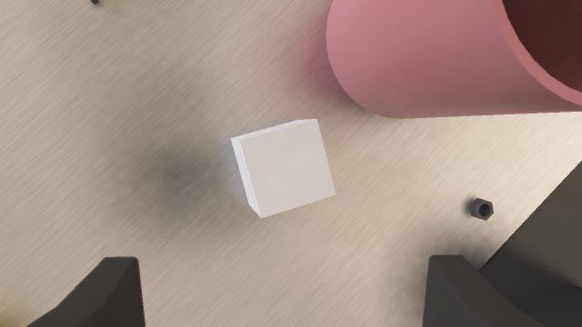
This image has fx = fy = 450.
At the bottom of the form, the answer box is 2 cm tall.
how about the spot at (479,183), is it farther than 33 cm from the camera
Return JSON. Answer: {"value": false}
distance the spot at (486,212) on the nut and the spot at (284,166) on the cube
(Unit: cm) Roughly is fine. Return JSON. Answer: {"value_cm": 12}
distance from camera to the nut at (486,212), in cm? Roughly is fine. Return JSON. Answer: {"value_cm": 23}
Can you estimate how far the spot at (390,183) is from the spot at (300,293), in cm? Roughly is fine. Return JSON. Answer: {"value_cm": 7}
